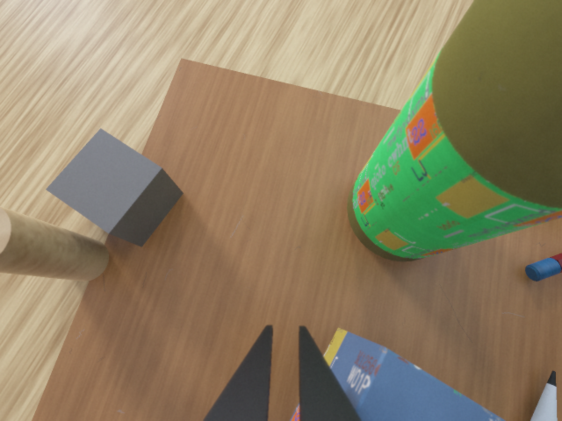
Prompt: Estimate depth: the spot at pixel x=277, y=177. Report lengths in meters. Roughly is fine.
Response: About 0.19 m.

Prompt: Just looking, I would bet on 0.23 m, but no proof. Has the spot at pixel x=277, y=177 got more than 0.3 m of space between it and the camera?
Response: No.

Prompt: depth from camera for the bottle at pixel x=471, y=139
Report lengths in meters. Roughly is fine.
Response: About 0.08 m.

